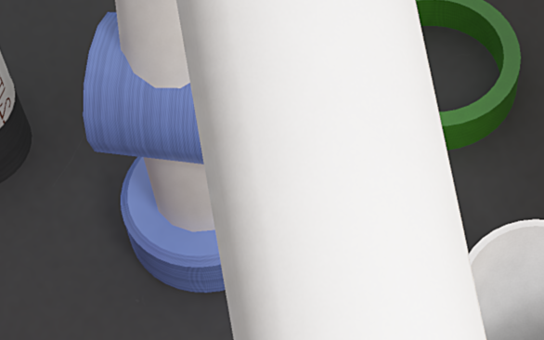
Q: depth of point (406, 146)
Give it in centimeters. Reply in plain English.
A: Relative to the camera, point (406, 146) sits at a depth of 24.4 cm.
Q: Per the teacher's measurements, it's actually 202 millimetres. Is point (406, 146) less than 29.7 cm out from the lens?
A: Yes.
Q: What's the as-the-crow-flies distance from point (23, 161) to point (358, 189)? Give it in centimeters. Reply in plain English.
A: A straight line from point (23, 161) to point (358, 189) would be 41.2 cm long.
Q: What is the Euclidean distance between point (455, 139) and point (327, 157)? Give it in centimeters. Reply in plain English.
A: Going straight from point (455, 139) to point (327, 157) covers 38.1 cm.
